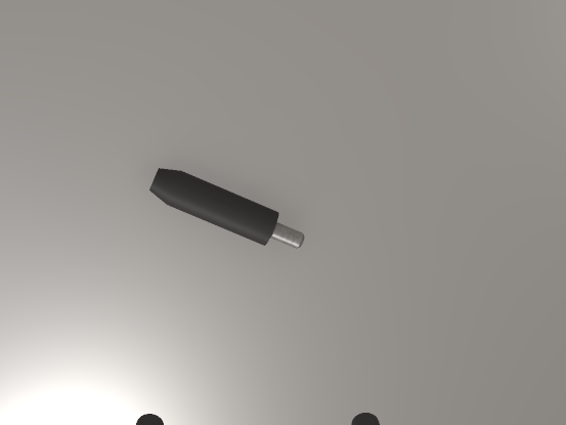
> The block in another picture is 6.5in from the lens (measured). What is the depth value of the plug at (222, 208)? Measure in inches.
9.7
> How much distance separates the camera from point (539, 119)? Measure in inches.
9.9
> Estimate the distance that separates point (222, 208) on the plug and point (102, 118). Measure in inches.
1.9
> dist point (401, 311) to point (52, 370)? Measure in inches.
4.9
